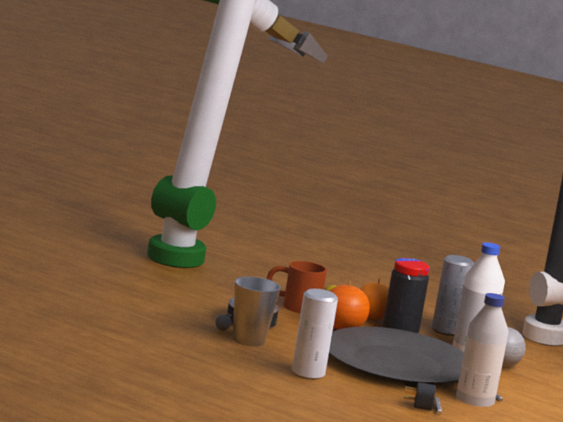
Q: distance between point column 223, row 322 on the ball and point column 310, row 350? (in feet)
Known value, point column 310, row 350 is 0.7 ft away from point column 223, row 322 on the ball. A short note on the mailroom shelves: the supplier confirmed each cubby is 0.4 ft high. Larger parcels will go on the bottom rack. 0.7 ft
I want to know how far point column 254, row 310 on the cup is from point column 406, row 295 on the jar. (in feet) 1 ft
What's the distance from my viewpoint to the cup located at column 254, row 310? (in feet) 8.6 ft
